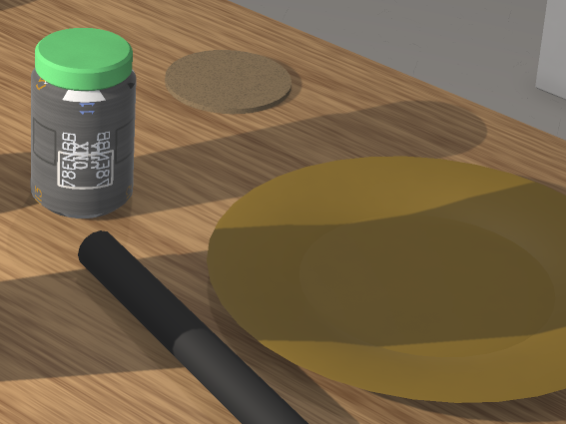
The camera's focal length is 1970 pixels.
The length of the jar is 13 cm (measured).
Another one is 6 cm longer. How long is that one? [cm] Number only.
19
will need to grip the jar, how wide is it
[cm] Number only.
7
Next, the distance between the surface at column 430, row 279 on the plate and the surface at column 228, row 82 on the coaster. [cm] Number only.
29.9
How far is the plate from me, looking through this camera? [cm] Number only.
130
